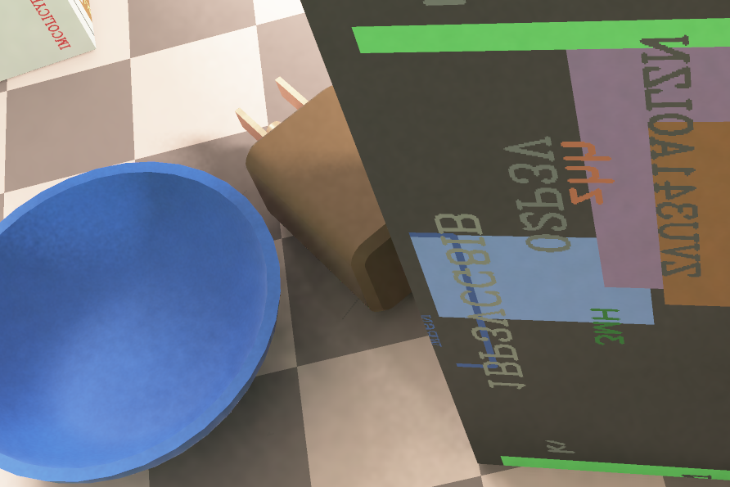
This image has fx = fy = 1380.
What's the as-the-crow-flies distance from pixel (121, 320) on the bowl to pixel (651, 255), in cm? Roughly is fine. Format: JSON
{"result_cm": 16}
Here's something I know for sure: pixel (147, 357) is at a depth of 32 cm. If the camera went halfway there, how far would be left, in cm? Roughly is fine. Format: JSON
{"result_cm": 16}
